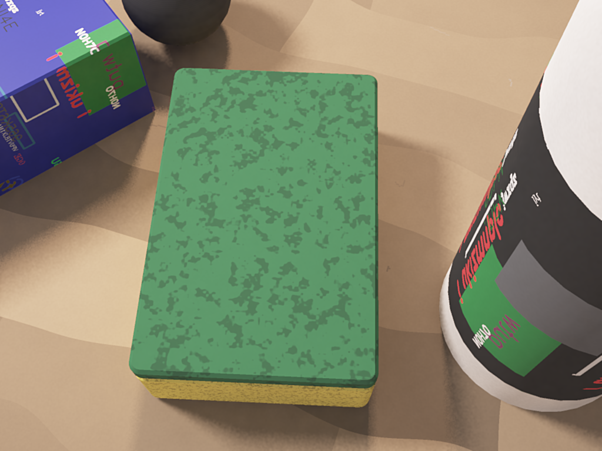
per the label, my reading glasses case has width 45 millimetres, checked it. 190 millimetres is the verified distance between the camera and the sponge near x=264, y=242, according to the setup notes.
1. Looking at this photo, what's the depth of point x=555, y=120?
115 millimetres
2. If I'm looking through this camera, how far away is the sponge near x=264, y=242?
190 millimetres
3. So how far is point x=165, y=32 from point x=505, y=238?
144 millimetres
